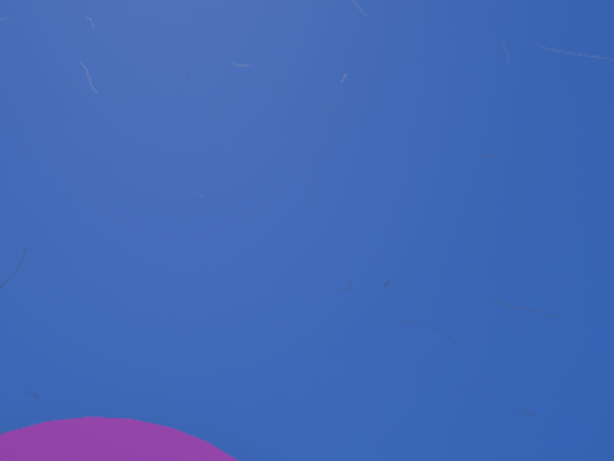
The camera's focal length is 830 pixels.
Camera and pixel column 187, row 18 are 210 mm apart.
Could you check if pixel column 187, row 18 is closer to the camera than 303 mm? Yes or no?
yes
